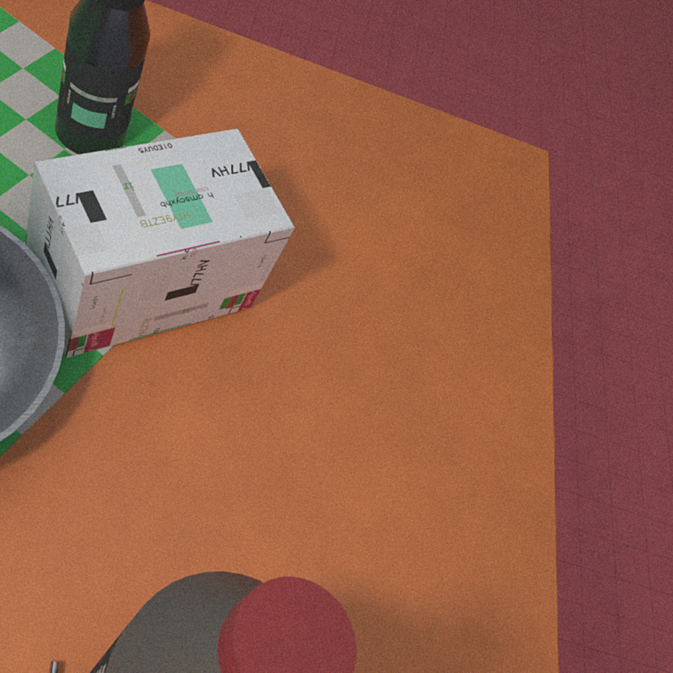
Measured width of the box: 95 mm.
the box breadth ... 95 mm.
